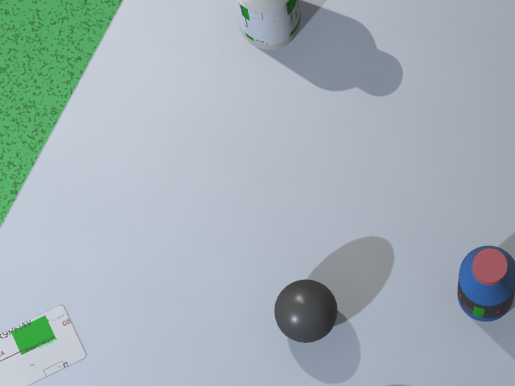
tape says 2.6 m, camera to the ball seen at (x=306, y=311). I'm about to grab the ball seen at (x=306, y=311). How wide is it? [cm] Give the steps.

Depth: about 260.0 cm (given)
Edges: (274, 315), (336, 307)
Size in pixels = sqrt((336 - 274)^2 + (315 - 307)^2) = 63 px
Focal length: about 2290 px
True size = depth * size in pixels / focal length = 260.0 * 63 / 2290 = 7.2 cm
